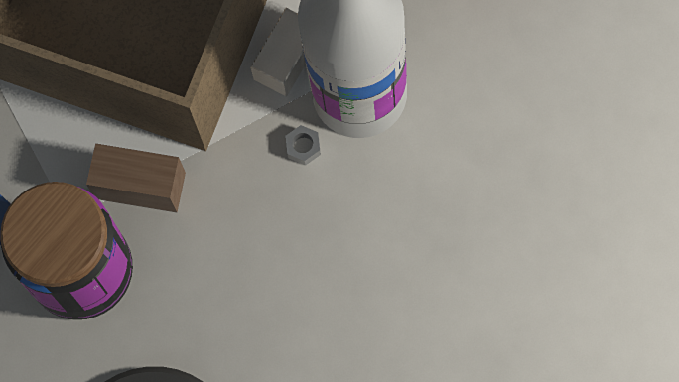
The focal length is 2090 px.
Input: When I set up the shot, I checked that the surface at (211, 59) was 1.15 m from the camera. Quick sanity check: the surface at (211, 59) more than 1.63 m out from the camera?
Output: no
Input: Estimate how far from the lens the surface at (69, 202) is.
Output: approximately 1.12 m
